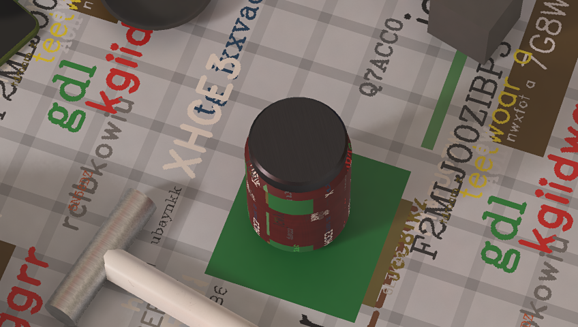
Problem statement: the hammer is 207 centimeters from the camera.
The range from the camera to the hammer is 207 centimeters.
